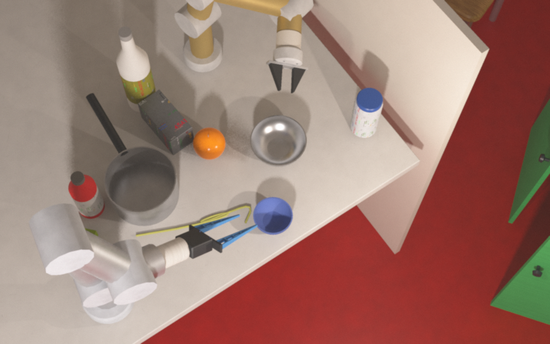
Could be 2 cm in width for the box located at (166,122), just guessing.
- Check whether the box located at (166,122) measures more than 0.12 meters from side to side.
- no
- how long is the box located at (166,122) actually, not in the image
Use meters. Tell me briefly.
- Approximately 0.16 meters.
